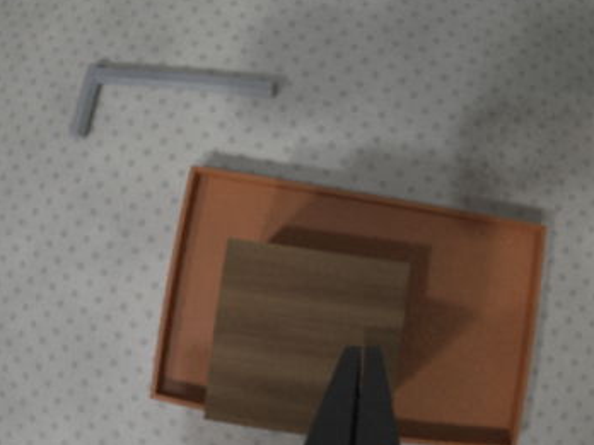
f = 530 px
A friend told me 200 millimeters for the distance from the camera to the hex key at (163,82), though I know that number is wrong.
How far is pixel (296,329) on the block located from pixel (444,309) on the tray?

75 millimeters.

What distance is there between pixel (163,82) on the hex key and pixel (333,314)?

127 millimeters.

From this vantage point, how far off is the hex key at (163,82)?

214 millimeters.

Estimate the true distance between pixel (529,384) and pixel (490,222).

68 millimeters.

